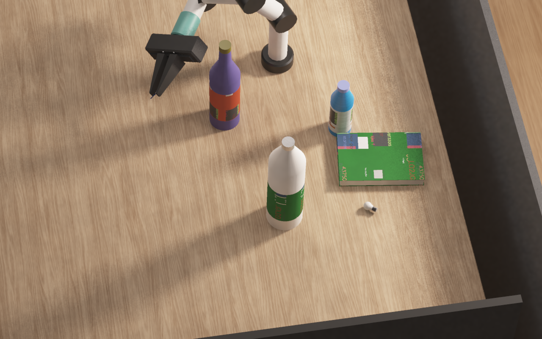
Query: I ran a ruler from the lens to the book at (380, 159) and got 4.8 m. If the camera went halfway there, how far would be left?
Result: 2.4 m
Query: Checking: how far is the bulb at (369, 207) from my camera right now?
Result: 4.73 m
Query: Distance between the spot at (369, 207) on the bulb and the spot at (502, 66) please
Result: 0.46 m
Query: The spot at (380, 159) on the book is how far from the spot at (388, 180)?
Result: 0.06 m
